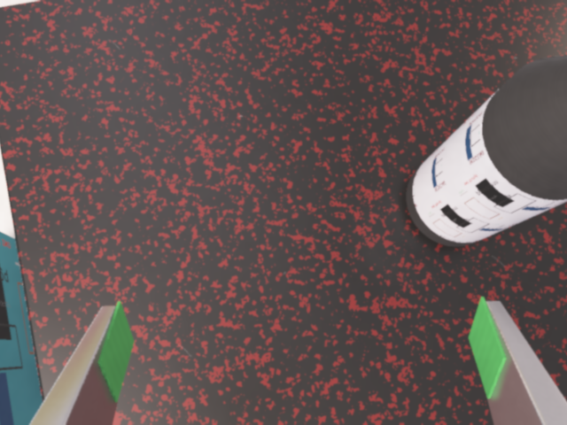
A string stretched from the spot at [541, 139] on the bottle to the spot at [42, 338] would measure 12.2 inches.
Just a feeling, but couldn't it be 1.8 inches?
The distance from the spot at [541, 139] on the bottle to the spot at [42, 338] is 12.2 inches.
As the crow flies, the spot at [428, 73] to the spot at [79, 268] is 11.7 inches.
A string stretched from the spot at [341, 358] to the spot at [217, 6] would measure 11.1 inches.
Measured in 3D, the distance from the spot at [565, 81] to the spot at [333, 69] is 8.2 inches.
